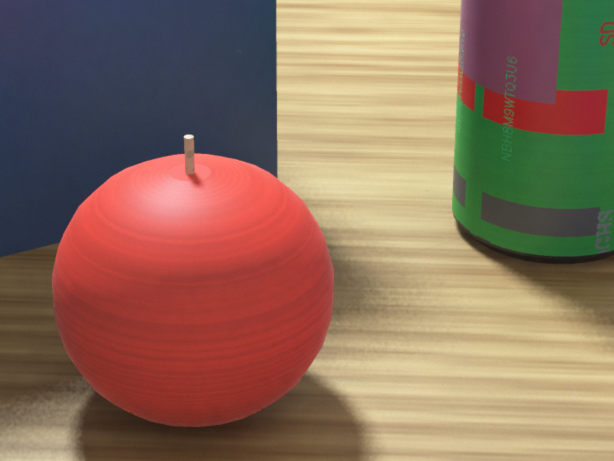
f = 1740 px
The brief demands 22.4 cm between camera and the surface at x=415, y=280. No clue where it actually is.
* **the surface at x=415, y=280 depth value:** 54.5 cm
